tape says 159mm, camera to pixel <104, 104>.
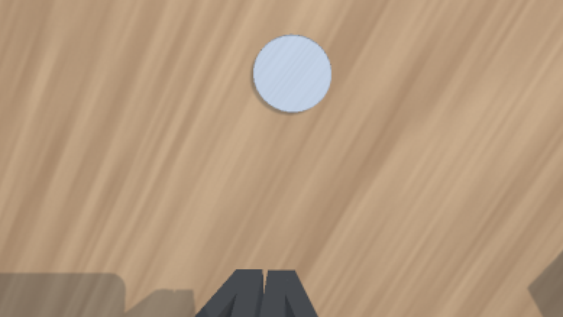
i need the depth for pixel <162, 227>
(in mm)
171mm
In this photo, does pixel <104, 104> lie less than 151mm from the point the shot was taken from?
No
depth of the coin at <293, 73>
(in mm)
150mm
